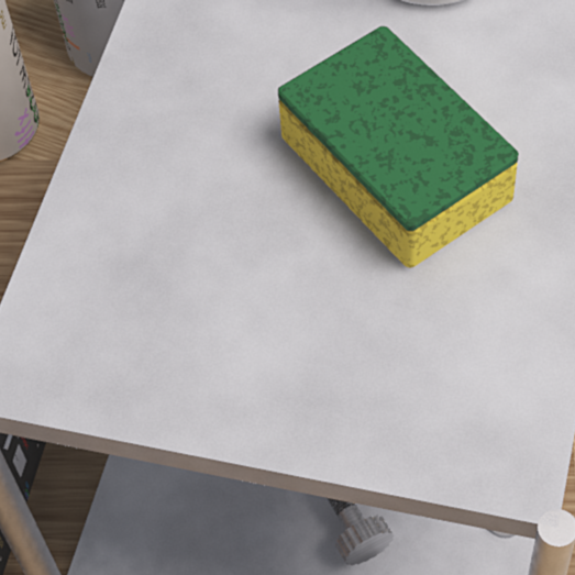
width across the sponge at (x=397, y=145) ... 6.6 cm
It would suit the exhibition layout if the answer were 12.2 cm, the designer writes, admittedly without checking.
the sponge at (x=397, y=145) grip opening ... 6.6 cm
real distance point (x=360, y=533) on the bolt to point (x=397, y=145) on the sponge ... 23.4 cm
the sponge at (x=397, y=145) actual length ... 9.7 cm
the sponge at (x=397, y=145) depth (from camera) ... 63.8 cm
